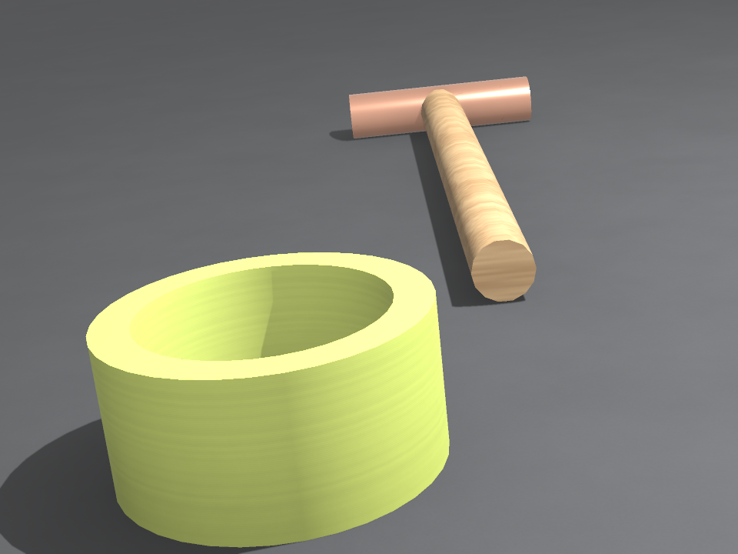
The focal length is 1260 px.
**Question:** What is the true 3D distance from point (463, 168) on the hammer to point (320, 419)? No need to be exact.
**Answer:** 28cm

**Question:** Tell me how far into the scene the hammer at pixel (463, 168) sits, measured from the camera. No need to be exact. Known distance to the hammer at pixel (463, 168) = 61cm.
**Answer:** 61cm

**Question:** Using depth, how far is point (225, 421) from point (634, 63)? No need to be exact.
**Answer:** 71cm

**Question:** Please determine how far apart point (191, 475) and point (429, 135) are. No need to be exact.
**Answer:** 42cm

